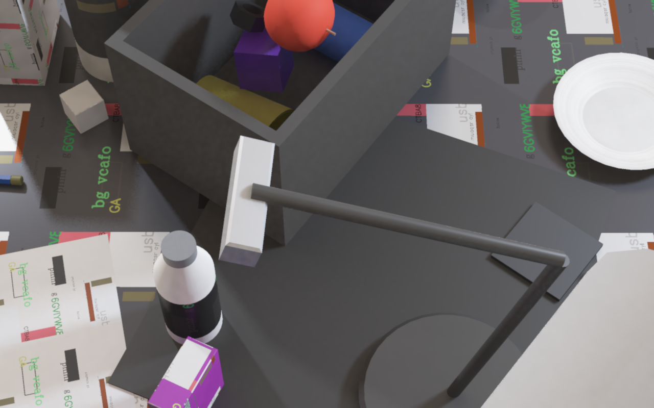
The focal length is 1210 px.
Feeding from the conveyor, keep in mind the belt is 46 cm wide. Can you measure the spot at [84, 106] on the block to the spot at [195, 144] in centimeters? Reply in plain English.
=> Going straight from the spot at [84, 106] on the block to the spot at [195, 144] covers 16.5 cm.
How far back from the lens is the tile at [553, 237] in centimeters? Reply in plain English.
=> The z-distance from the camera to the tile at [553, 237] is 118.6 cm.
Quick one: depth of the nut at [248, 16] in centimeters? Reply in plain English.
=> The scene depth at the nut at [248, 16] is 118 cm.
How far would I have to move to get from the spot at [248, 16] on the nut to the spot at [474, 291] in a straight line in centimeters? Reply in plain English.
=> As the crow flies, the spot at [248, 16] on the nut to the spot at [474, 291] is 34.6 cm.
